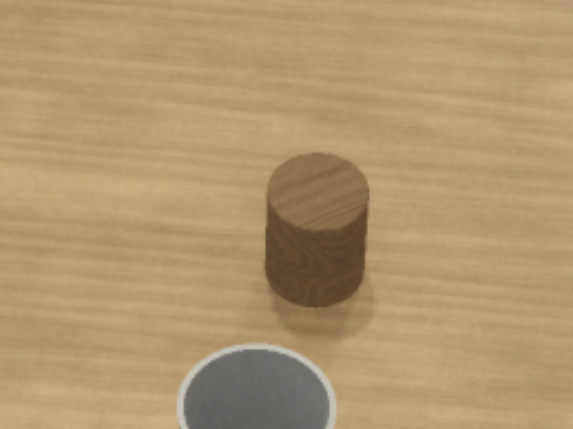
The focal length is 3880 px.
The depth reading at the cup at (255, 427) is 1.74m.
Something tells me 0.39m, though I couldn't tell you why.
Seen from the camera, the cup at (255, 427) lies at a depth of 1.74m.
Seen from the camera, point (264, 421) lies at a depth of 1.74m.
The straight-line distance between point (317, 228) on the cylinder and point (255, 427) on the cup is 0.12m.
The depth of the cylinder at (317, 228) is 1.82m.
